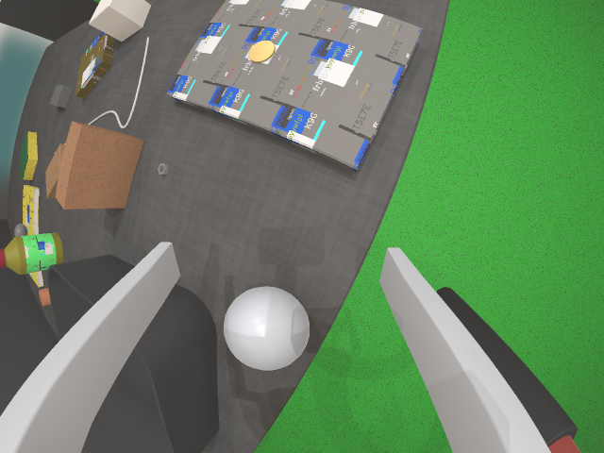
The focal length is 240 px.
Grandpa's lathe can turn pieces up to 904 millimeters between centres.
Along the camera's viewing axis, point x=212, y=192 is 186 millimeters out.
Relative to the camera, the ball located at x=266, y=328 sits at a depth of 125 millimeters.
